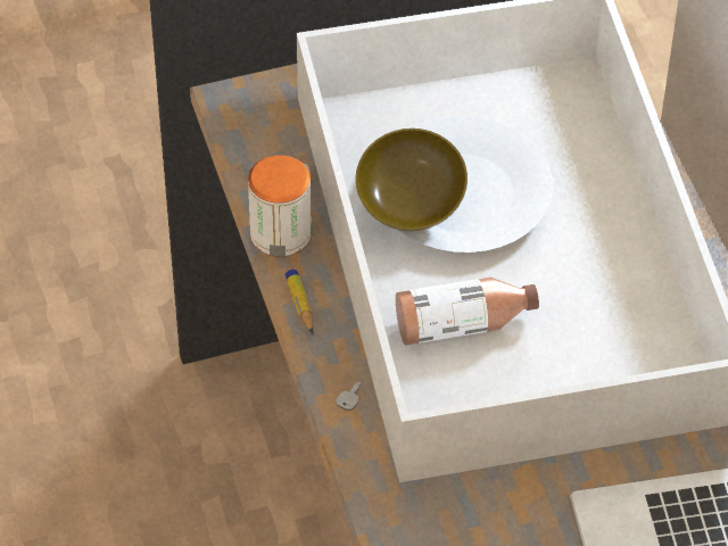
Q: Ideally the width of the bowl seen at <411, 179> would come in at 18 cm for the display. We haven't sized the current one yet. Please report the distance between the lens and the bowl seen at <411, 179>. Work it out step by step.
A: Real size ≈ 13.4 cm
Edges: (356, 179), (466, 179)
Size in the image = 466 - 356 = 110 px
Focal length ≈ 2530 px
Depth = focal length * real size / size in the image = 2530 * 13.4 / 110 = 308.2 cm
